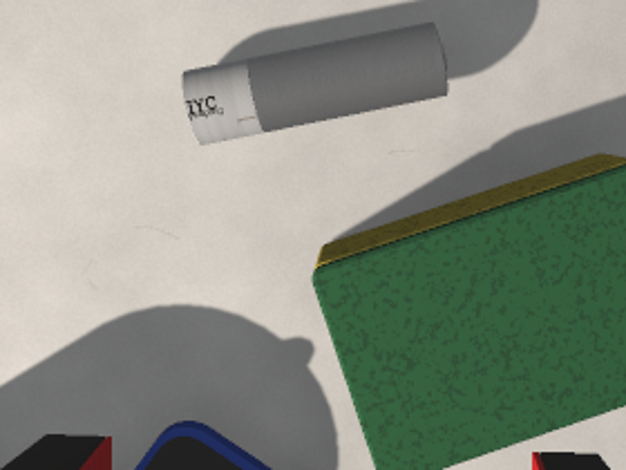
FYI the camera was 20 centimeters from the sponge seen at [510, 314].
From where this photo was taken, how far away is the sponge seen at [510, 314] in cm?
20 centimeters.

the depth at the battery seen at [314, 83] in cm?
Approximately 21.3 centimeters.

